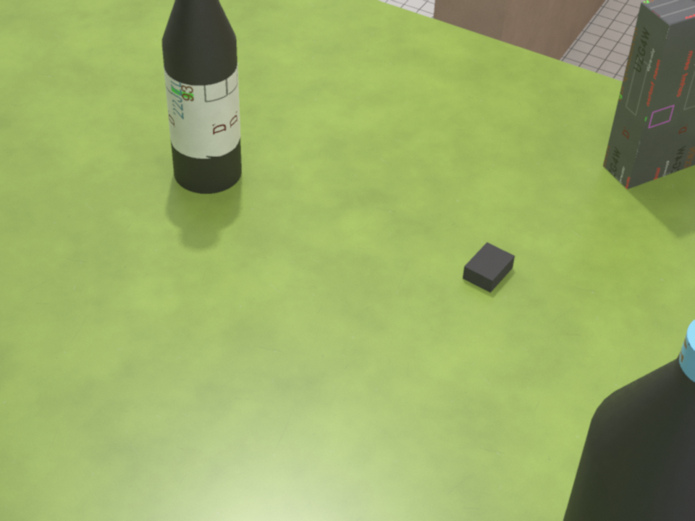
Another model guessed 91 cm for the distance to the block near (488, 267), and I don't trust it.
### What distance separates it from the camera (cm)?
96.6

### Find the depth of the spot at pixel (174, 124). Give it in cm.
99.9

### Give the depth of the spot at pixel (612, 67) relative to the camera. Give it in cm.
225.5

